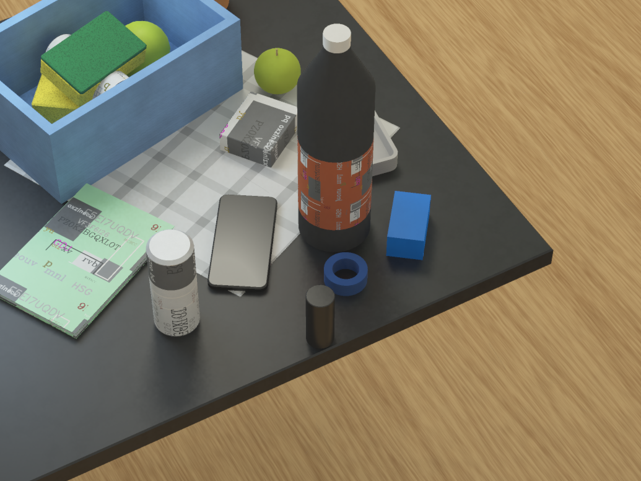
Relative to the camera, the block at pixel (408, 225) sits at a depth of 1.97 meters.
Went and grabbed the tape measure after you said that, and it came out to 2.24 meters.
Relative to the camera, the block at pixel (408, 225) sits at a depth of 2.24 meters.
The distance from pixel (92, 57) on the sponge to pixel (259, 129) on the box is 0.26 meters.
